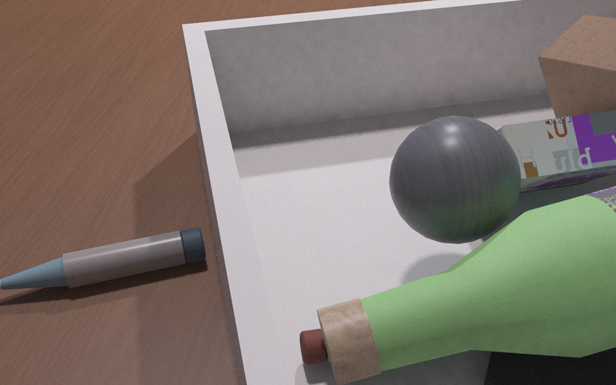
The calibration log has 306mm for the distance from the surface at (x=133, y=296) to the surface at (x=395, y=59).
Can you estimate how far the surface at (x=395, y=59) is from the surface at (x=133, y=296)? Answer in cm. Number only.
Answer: 30.6
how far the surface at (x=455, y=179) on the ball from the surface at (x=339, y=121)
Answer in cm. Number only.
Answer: 25
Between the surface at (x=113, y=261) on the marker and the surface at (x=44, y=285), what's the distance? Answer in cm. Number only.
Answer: 4.7
